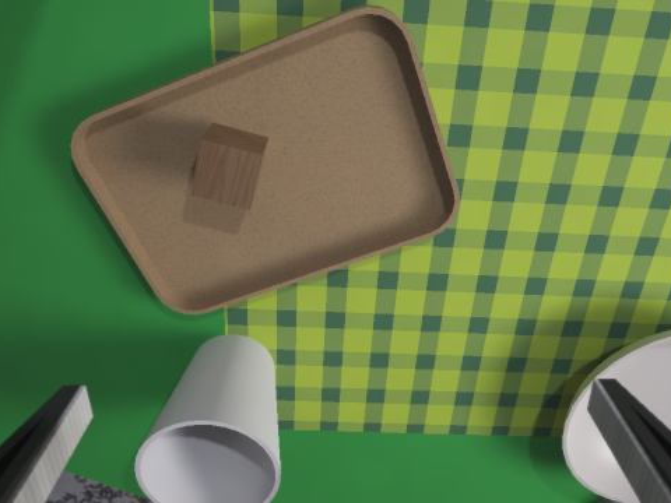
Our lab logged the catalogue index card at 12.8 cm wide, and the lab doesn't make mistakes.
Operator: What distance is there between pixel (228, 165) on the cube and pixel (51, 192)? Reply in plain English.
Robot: Roughly 12.9 cm in a straight line.
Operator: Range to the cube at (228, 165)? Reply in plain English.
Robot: It's 31.9 cm away.
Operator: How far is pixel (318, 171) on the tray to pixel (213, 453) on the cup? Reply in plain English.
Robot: Somewhere around 20.6 cm.
